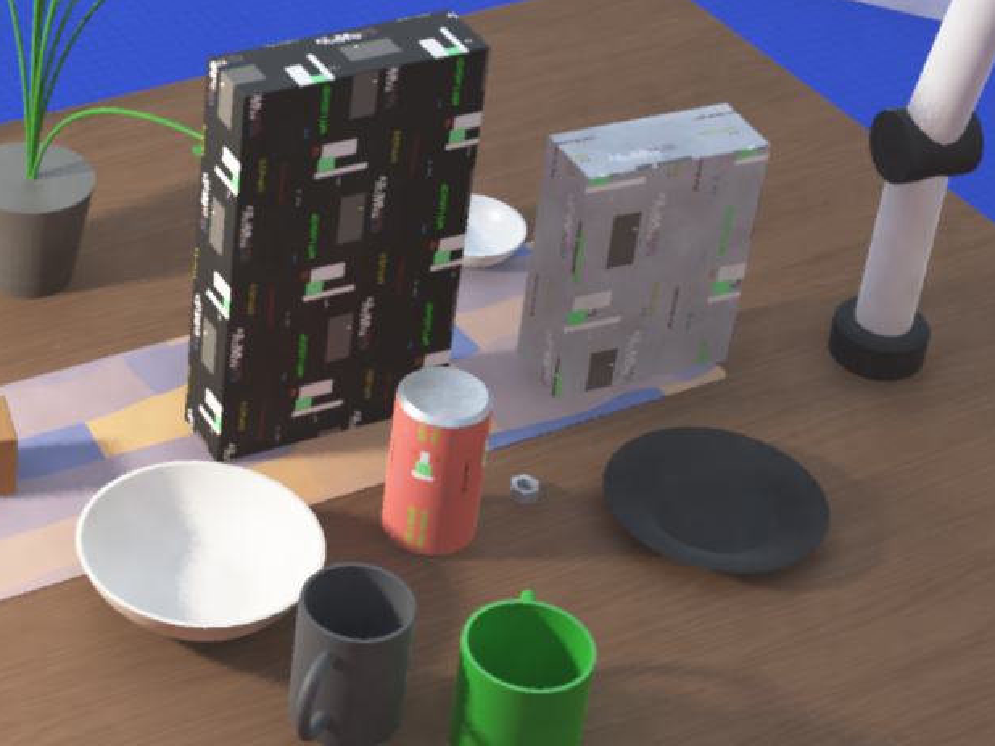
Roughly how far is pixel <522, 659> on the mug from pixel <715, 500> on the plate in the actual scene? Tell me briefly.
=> ~0.9 ft
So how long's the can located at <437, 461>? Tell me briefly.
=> 0.4 ft, roughly.
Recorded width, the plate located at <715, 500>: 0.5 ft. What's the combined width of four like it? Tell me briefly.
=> That comes to 2 ft.
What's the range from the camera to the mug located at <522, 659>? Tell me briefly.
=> 5.4 ft from the camera.
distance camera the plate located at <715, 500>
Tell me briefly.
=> That's 6 ft.
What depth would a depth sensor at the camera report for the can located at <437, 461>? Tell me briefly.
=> That's 5.7 ft.
